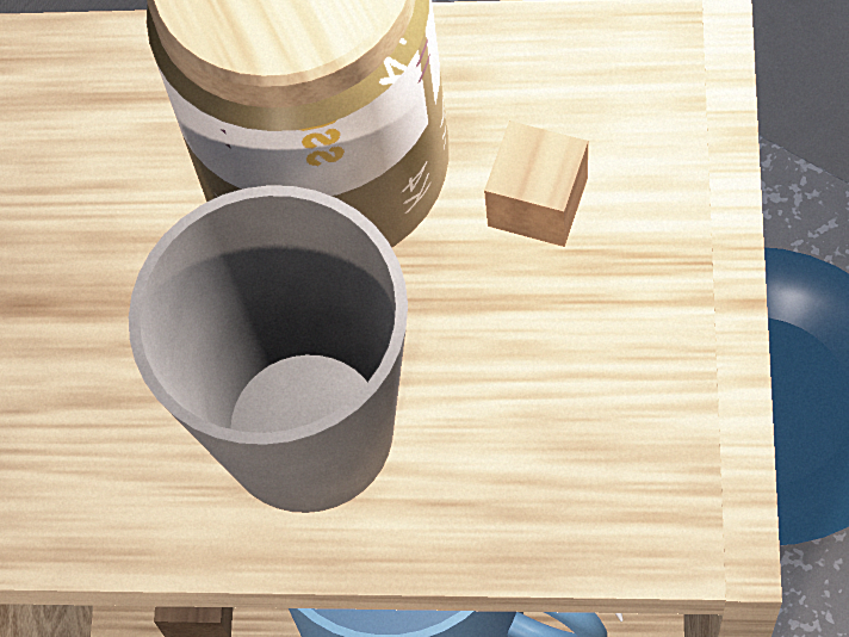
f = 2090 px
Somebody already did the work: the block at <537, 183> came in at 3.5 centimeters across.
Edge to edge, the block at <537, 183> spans 3.5 centimeters.
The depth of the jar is 66.3 centimeters.
